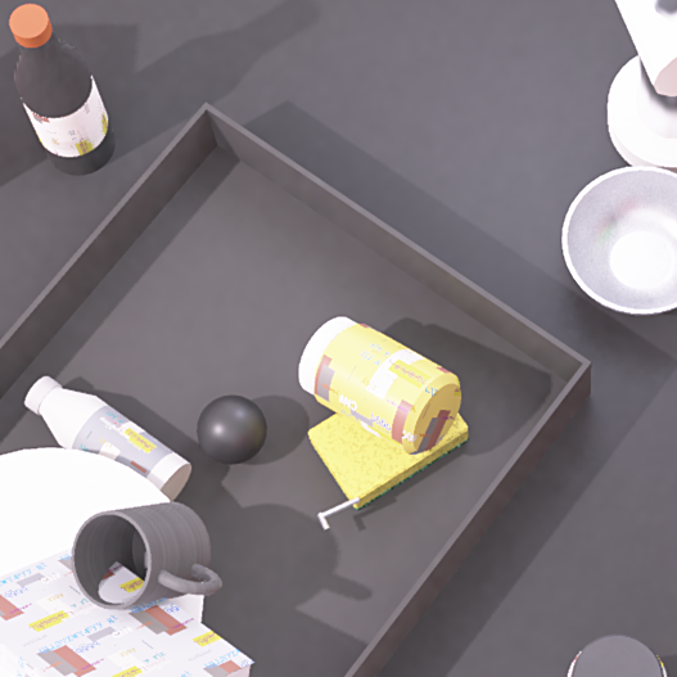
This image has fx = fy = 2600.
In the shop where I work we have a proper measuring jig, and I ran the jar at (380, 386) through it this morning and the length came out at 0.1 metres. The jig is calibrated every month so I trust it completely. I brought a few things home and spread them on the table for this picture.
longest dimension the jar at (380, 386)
The true length of the jar at (380, 386), not its pixel size, is 0.1 metres.

